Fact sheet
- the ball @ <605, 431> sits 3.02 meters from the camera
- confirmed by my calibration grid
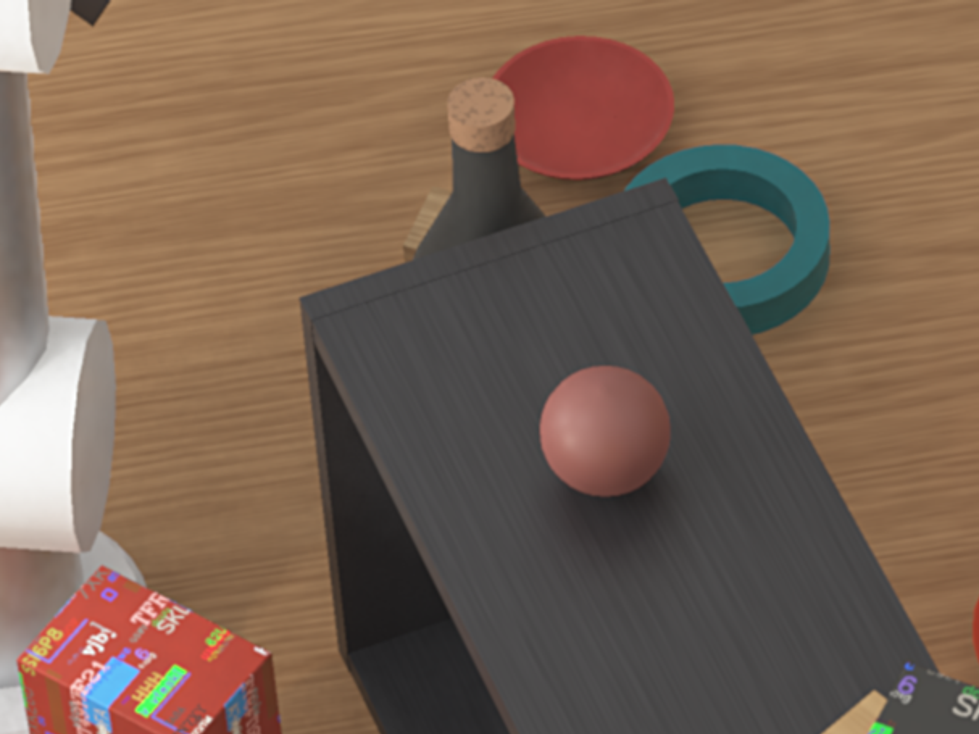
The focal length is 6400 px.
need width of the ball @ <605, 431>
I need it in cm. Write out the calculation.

Distance from the camera = 302.0 cm (given)
Edges: (560, 385), (651, 476)
Apparent span = sqrt((651 - 560)^2 + (476 - 385)^2) = 129 px
Real span = distance from the camera * apparent span / focal length = 302.0 * 129 / 6400 = 6.1 cm
